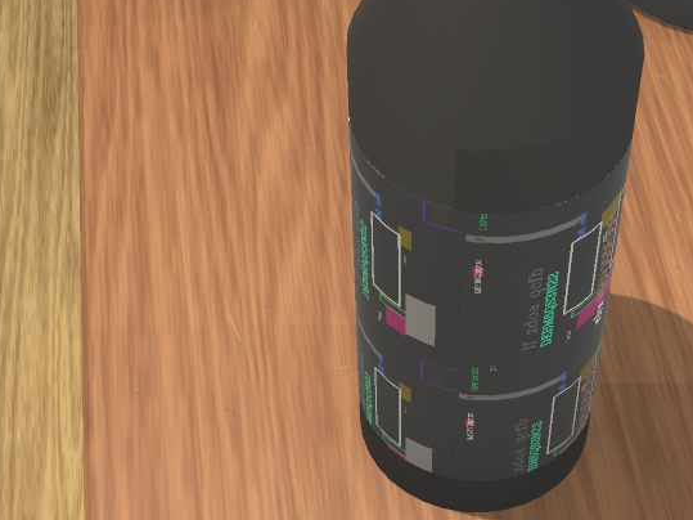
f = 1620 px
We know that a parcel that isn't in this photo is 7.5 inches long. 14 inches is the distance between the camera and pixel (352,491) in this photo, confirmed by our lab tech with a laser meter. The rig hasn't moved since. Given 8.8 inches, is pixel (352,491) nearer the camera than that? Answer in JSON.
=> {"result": false}
